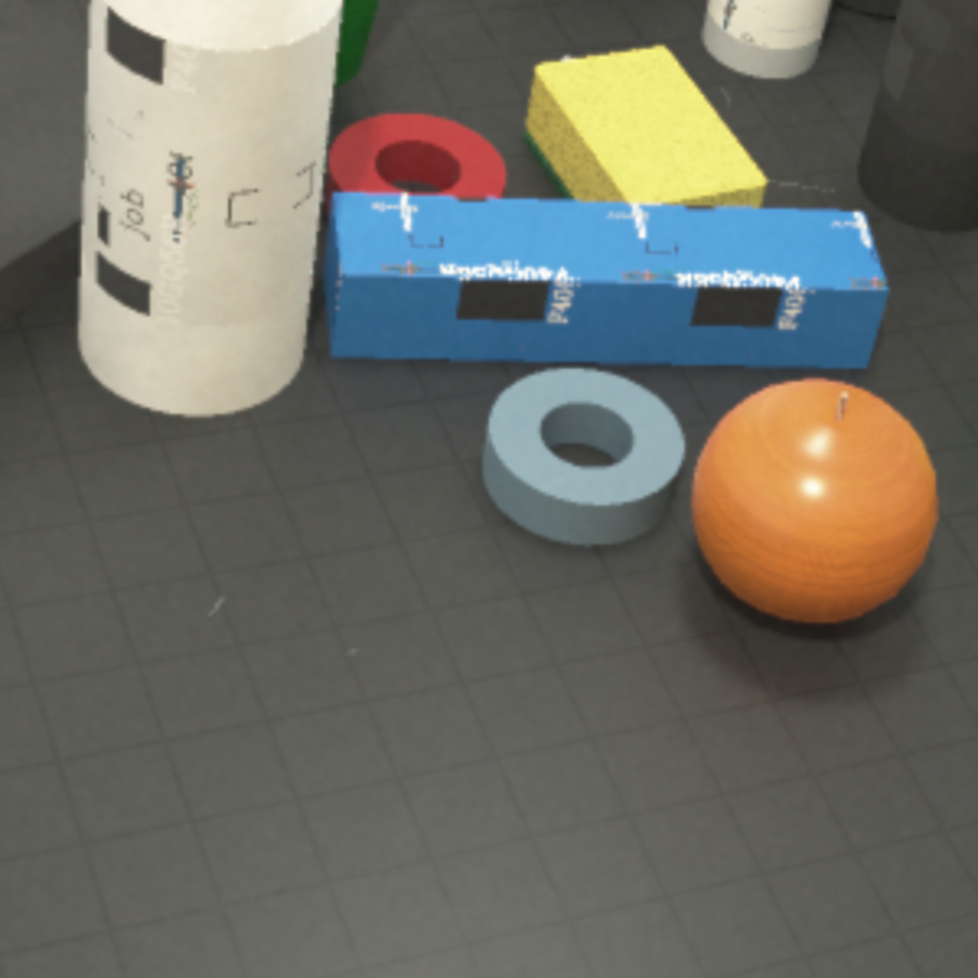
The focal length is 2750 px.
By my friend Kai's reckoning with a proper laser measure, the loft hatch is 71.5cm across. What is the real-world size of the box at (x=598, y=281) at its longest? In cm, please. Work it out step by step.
Depth ≈ 95.6 cm
Edges: (324, 274), (884, 287)
Span in the image = √((884 − 324)² + (287 − 274)²) = 560 px
Actual span = depth × span in the image / focal length = 95.6 × 560 / 2750 = 19.5 cm
